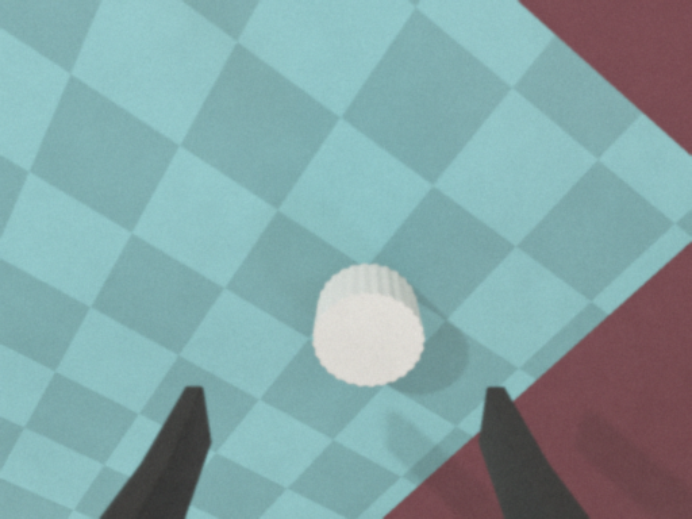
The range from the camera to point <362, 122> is 16 centimeters.
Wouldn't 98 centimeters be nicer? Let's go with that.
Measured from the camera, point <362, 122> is 16 centimeters away.
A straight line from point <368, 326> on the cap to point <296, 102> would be 8 centimeters long.
